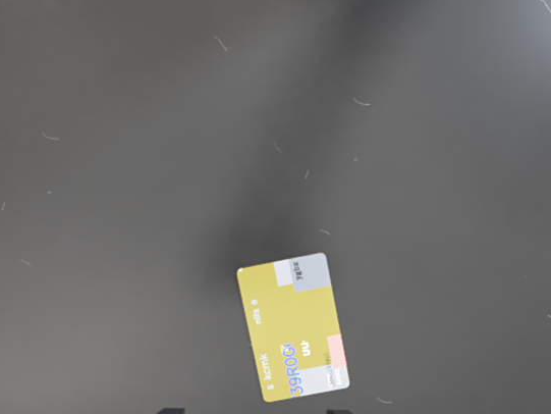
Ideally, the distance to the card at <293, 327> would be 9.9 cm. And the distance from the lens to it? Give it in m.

0.238m.

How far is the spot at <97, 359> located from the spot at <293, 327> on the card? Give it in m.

0.123m.

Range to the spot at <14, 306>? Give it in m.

0.232m.

